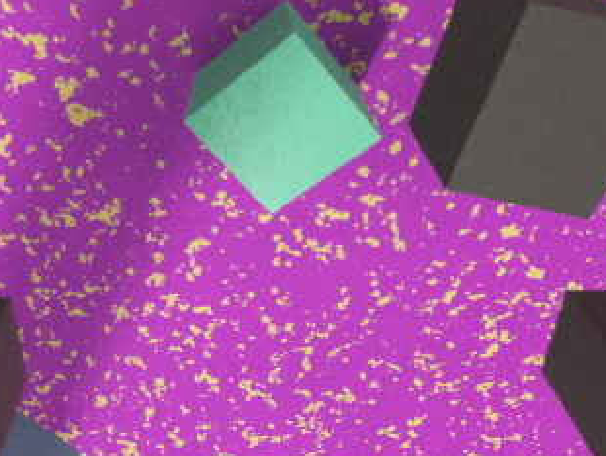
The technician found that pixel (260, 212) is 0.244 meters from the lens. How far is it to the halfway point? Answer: 0.122 meters
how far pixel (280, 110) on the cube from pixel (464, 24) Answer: 0.068 meters
